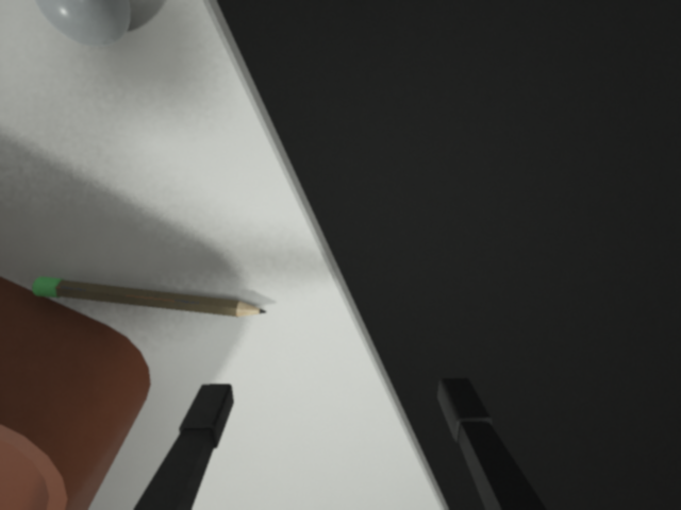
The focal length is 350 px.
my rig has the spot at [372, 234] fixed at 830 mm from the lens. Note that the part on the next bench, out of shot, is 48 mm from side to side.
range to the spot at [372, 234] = 830 mm
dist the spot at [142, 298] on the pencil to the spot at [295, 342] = 87 mm
